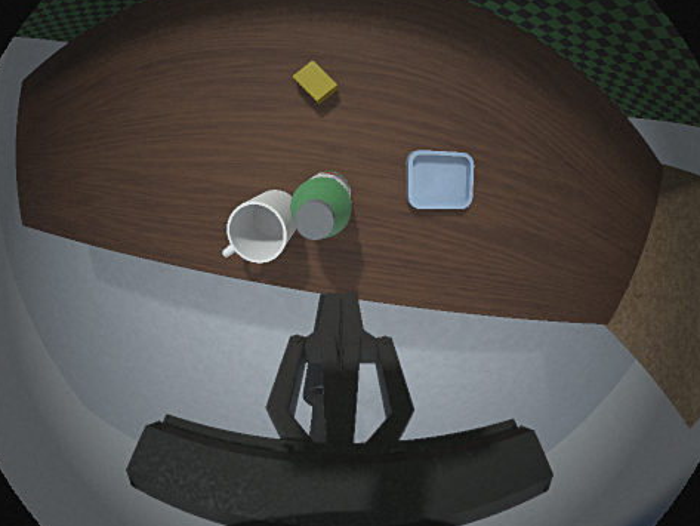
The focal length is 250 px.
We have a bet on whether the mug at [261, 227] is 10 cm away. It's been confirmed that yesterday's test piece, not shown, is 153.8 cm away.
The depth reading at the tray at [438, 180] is 31.2 cm.
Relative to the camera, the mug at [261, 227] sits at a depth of 33.8 cm.
